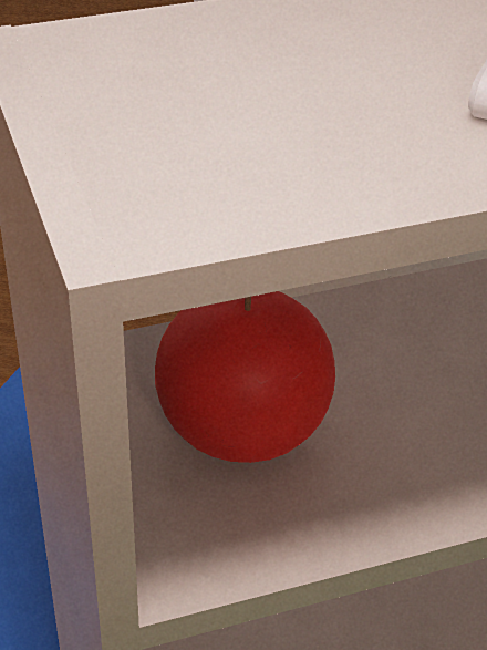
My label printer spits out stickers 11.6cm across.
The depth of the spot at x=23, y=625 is 78.7cm.
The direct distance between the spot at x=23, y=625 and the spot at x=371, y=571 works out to 43.9cm.
